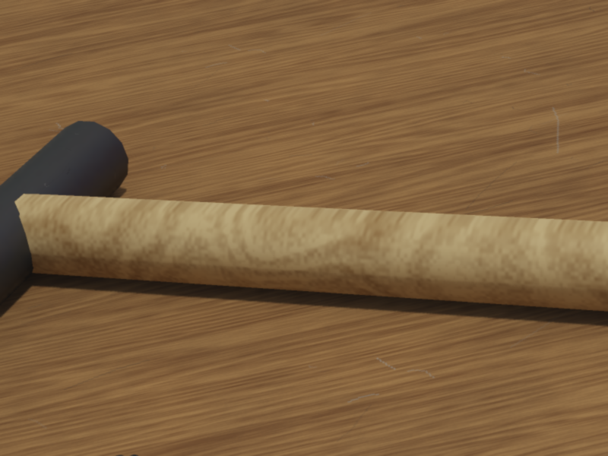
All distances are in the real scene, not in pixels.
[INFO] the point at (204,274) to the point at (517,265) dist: 0.098 m
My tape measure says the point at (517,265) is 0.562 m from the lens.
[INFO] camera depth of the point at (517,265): 0.562 m
